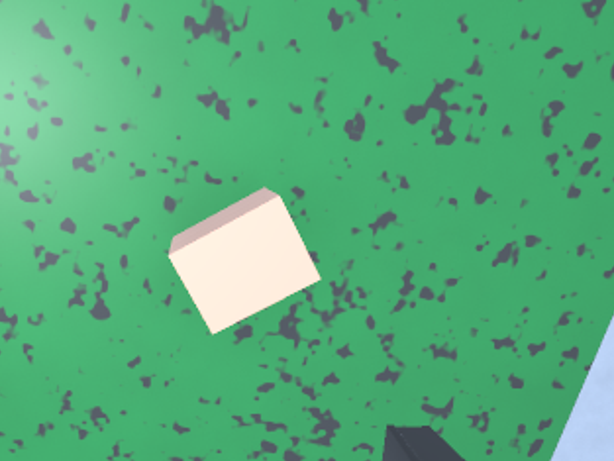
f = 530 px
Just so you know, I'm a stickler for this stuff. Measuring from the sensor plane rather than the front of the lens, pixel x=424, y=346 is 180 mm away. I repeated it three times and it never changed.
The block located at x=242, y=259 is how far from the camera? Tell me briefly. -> 132 mm from the camera.
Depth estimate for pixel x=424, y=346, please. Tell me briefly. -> According to the information above, 180 mm.
